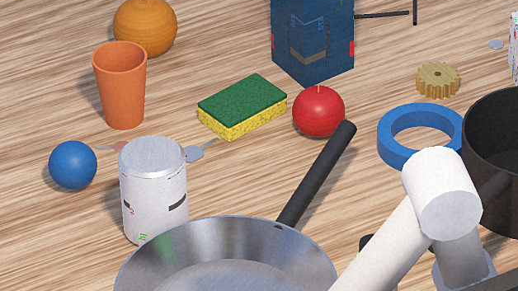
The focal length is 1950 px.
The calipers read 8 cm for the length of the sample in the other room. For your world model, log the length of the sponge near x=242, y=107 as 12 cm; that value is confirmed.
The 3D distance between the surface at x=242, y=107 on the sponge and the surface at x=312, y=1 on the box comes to 19 cm.
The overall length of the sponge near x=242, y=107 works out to 12 cm.
